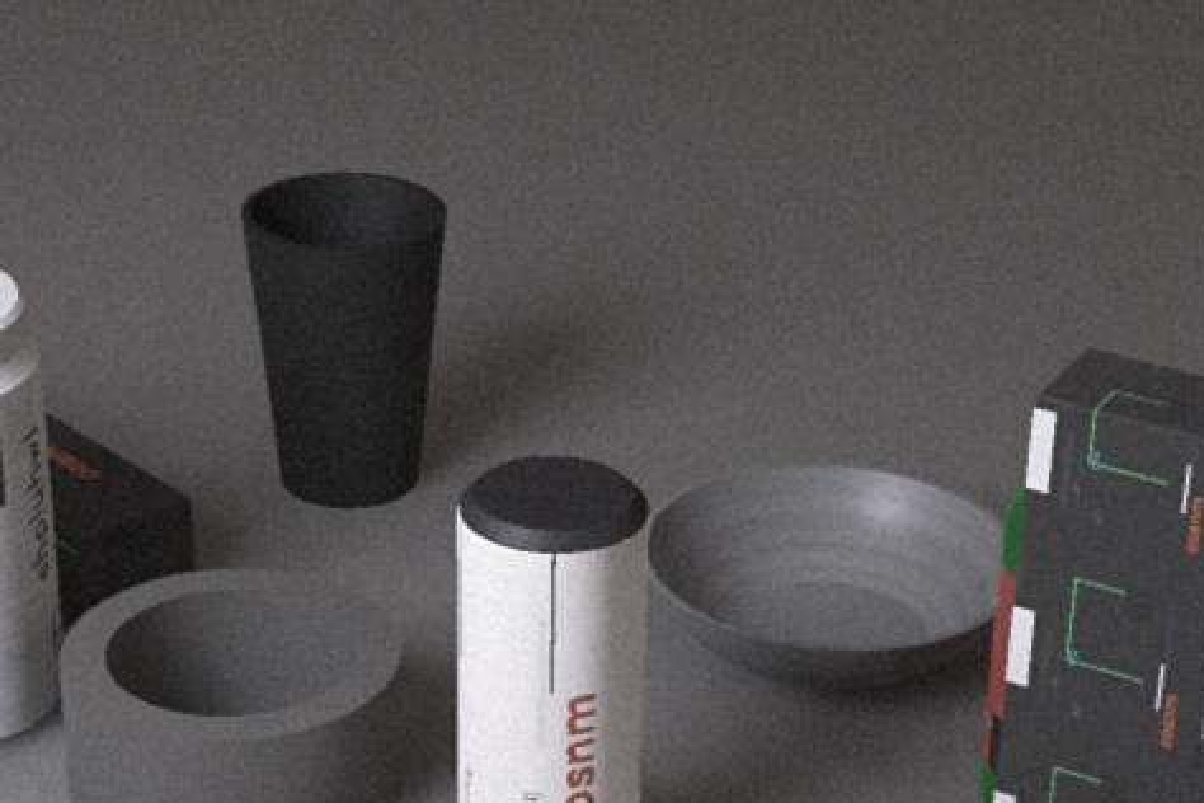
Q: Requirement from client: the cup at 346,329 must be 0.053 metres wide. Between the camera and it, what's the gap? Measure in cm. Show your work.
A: True size ≈ 6.0 cm
Endpoints: (262, 340), (433, 340)
Size in the image = 433 − 262 = 171 px
Focal length ≈ 3050 px
Distance from the camera = focal length × true size / size in the image = 3050 × 6.0 / 171 = 107.0 cm
